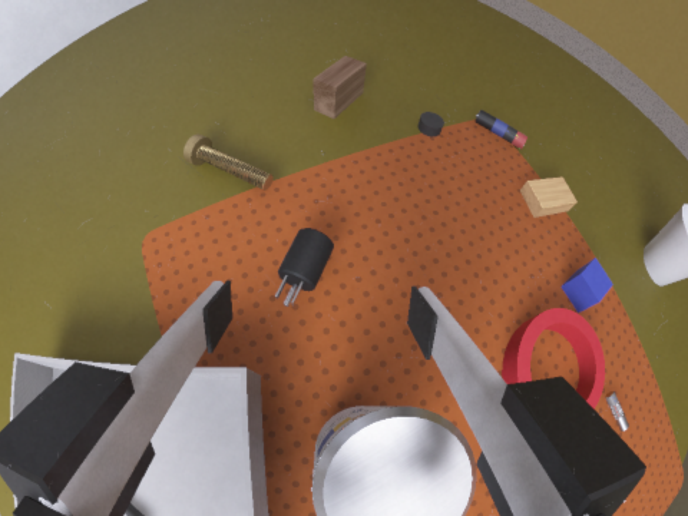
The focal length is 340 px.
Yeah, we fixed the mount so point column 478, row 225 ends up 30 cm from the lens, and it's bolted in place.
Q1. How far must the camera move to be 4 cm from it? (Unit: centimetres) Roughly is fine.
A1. 26

